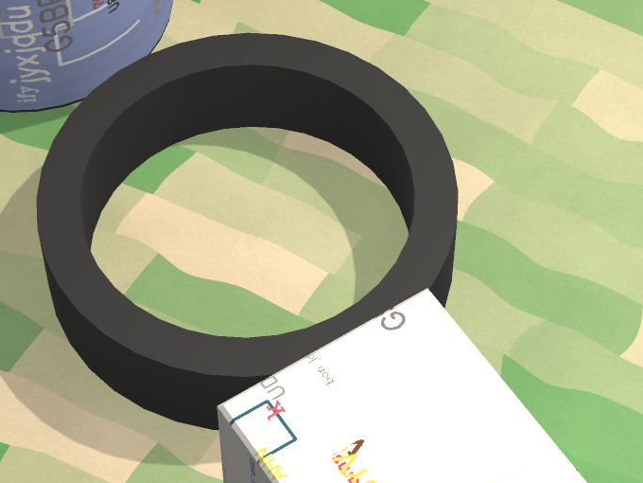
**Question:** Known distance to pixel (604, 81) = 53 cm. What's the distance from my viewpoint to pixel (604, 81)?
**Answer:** 53 cm

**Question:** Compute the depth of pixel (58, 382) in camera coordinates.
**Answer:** 48 cm

